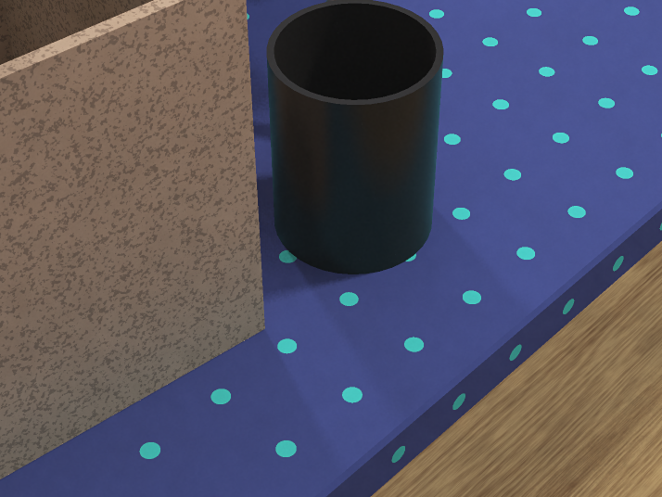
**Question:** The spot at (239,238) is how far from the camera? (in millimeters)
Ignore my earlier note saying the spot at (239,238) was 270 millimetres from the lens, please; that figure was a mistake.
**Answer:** 502

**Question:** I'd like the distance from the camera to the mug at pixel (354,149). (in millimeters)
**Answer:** 520

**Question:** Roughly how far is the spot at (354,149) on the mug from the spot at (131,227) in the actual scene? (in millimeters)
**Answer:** 103

